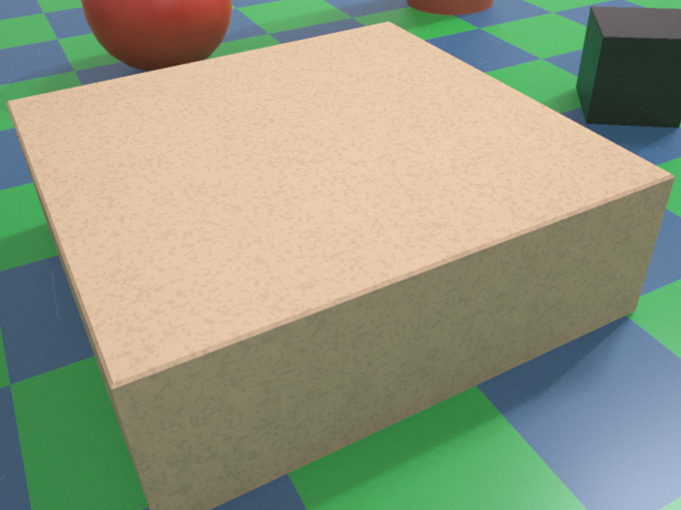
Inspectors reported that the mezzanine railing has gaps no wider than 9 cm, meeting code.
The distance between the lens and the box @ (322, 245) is 17 cm.
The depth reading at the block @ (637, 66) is 31 cm.
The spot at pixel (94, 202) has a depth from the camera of 19 cm.
